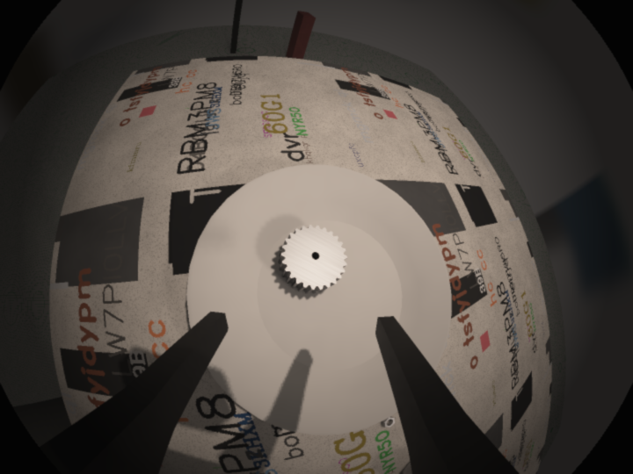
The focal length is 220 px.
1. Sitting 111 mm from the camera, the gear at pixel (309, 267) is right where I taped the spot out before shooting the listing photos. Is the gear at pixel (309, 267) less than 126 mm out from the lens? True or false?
True.
